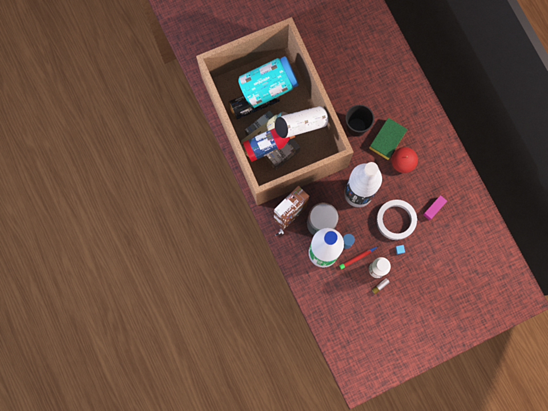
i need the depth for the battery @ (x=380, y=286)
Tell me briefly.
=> That's 2.16 m.
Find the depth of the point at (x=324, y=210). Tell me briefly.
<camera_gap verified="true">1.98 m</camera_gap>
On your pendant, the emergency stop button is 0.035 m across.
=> It's 1.98 m.
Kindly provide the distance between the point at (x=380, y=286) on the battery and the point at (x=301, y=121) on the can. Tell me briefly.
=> I get 0.45 m.
